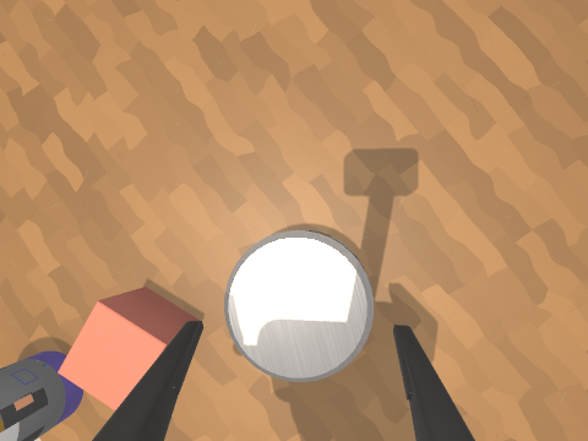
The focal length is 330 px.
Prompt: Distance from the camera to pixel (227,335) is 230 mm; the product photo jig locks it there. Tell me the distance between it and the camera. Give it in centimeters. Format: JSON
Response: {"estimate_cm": 23}

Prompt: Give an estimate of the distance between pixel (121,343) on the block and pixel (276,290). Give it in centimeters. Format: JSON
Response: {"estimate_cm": 8.9}

